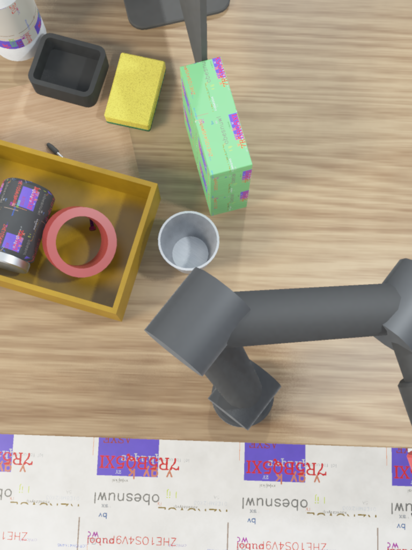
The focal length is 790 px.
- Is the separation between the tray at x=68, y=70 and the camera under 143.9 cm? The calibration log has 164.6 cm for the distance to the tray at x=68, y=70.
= Nope
